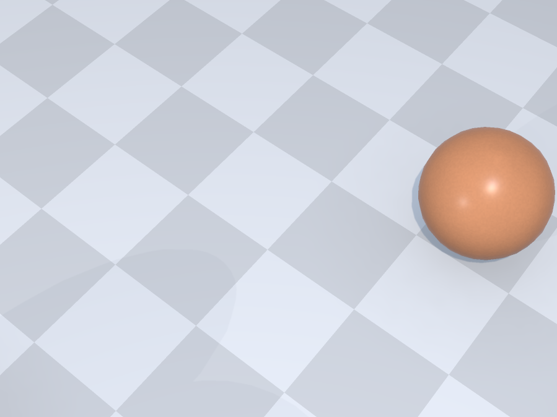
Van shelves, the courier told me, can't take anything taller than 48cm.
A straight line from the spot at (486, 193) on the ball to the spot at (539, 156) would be 2.3cm long.
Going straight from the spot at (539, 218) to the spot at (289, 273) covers 8.2cm.
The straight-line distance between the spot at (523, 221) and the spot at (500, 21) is 12.3cm.
